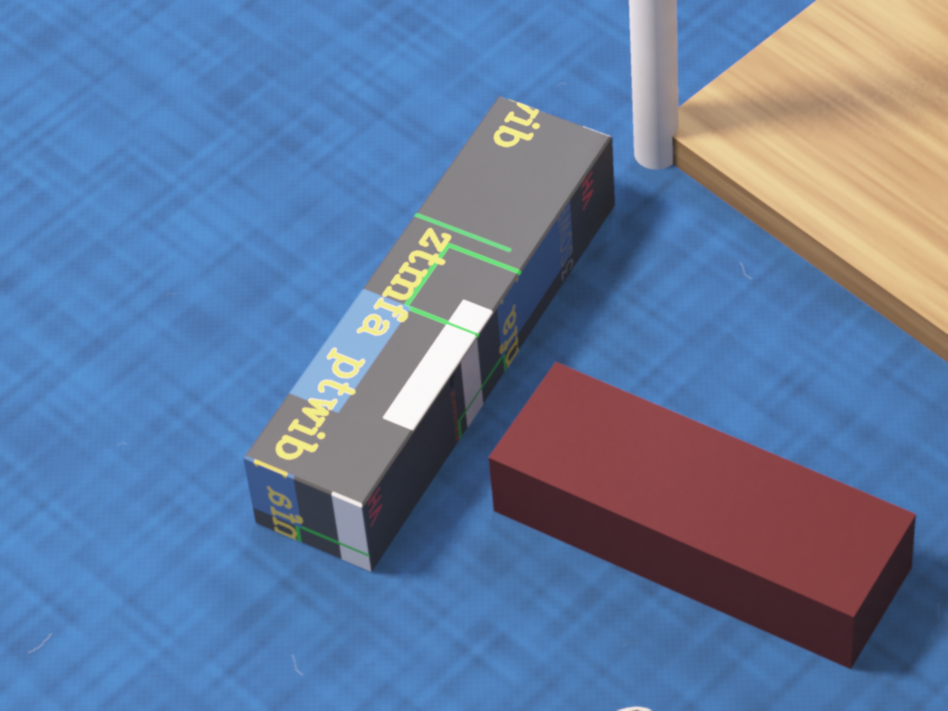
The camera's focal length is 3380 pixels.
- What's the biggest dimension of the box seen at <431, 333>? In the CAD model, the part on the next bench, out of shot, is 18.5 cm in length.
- 18 cm.
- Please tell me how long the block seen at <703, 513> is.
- 13.7 cm.
